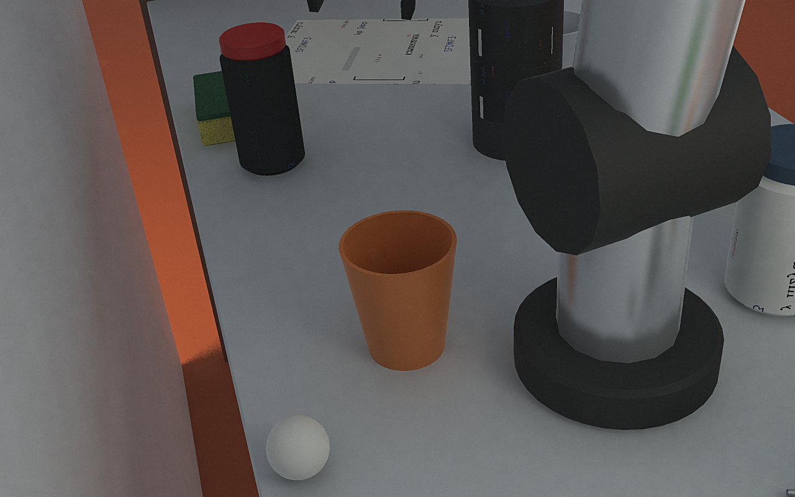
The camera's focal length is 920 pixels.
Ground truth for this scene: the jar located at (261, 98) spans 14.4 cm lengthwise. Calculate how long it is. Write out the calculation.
Physical size ≈ 14.4 cm (as stated)
So the length is 14.4 cm.
